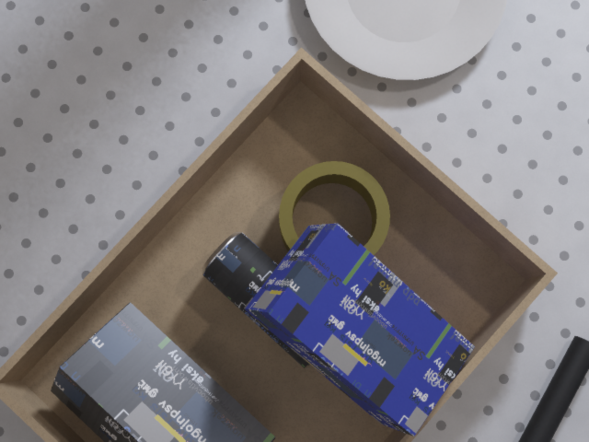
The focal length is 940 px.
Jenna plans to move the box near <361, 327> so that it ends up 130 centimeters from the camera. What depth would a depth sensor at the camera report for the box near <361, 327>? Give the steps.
Actual size: about 17.6 cm
Edges: (282, 259), (442, 393)
Apparent size = sqrt((442 - 282)^2 + (393 - 259)^2) = 209 px
Distance from the camera = focal length * actual size / apparent size = 940 * 17.6 / 209 = 79.2 cm
